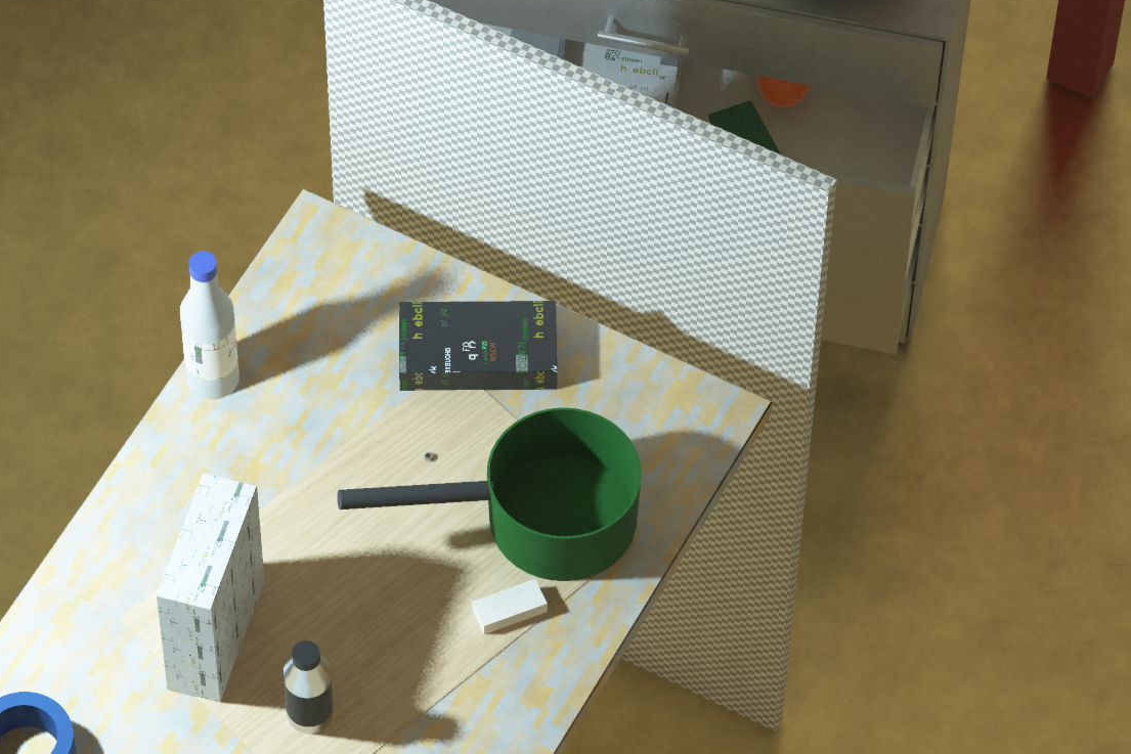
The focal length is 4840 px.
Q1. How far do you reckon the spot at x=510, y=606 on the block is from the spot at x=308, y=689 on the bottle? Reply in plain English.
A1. A straight line from the spot at x=510, y=606 on the block to the spot at x=308, y=689 on the bottle would be 0.27 meters long.

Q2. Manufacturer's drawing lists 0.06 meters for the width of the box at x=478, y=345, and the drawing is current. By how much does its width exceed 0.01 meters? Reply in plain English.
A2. Going by the figure you gave, it's 0.05 meters.

